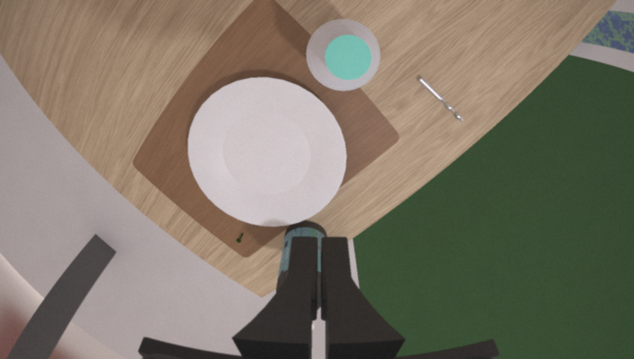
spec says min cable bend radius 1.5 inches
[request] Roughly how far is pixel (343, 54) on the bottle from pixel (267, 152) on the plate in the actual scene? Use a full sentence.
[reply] Measured in 3D, the distance from pixel (343, 54) on the bottle to pixel (267, 152) on the plate is 7.3 inches.
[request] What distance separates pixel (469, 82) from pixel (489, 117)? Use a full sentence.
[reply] A string stretched from pixel (469, 82) to pixel (489, 117) would measure 2.3 inches.
